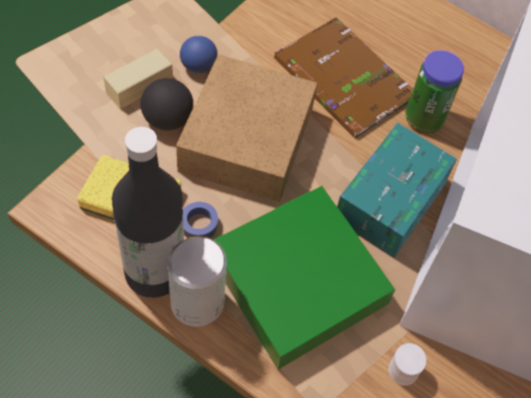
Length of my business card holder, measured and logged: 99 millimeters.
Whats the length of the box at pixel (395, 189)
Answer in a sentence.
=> That's around 164 millimeters.
